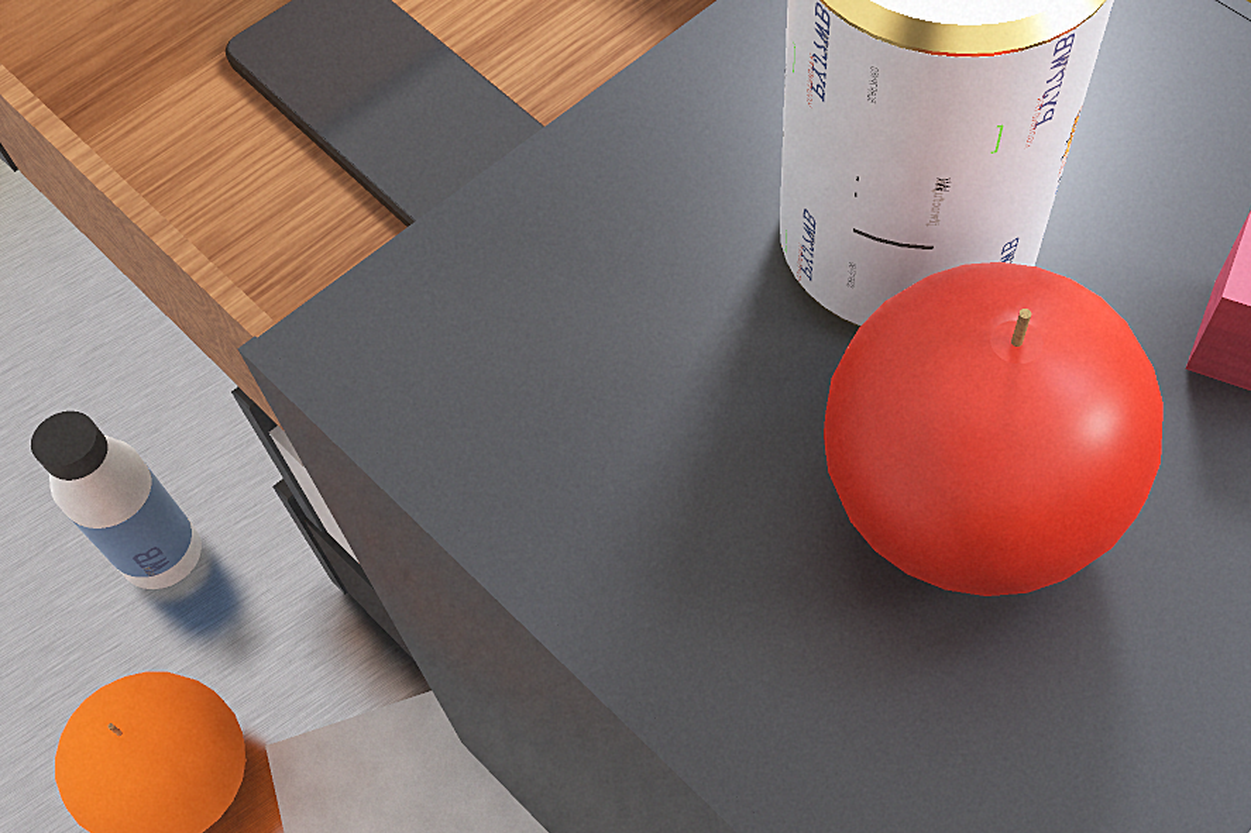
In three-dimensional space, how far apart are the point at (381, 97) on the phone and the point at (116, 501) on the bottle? Roughly 242 millimeters in a straight line.
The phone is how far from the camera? It's 565 millimeters away.
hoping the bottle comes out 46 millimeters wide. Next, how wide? 44 millimeters, roughly.
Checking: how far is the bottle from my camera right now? The depth is 663 millimeters.
